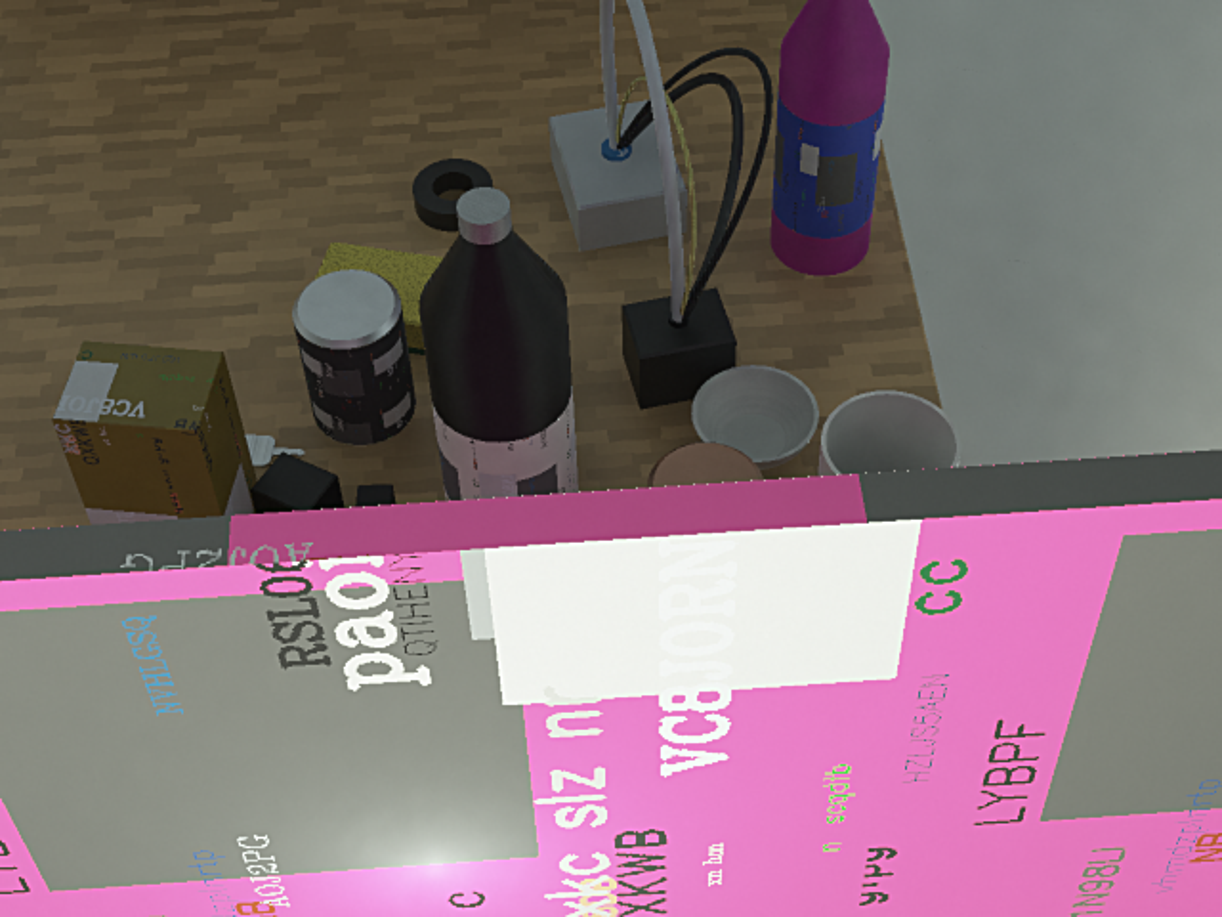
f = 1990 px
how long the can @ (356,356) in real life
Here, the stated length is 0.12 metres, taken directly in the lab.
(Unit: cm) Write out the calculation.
True span: about 12.0 cm (as stated)
There's nothing to calculate: the length is 12.0 cm.
